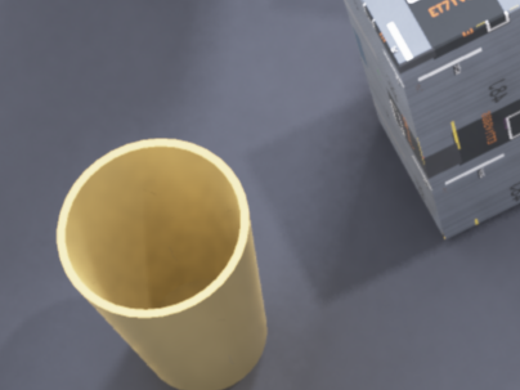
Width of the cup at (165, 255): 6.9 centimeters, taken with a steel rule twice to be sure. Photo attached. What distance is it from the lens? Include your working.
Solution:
Actual span = 6.9 cm (given)
Edge pixels: (111, 323), (245, 199)
Span in the image = √((245 - 111)² + (323 - 199)²) = 183 px
Focal length ≈ 2850 px
Distance from the camera = focal length × actual span / span in the image = 2850 × 6.9 / 183 = 107.5 cm
